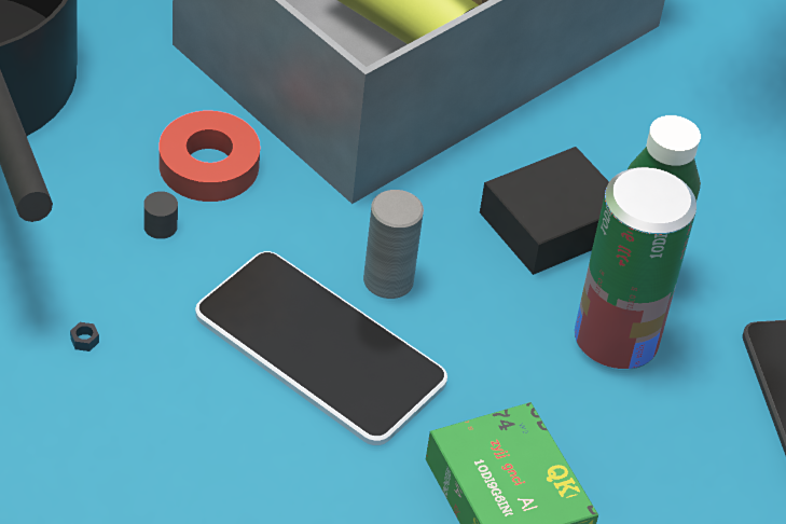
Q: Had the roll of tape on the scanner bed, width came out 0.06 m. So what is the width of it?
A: Width-wise, the roll of tape comes in at 0.06 m.
